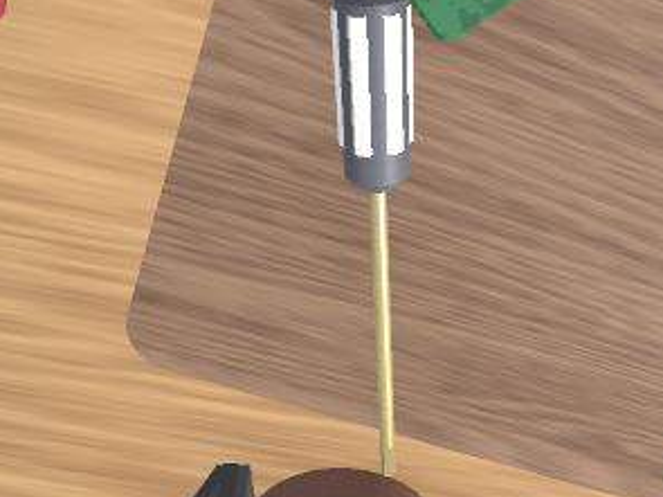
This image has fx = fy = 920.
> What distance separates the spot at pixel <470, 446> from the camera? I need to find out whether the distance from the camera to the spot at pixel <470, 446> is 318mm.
The depth is 241mm.
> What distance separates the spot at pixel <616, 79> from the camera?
186mm or so.
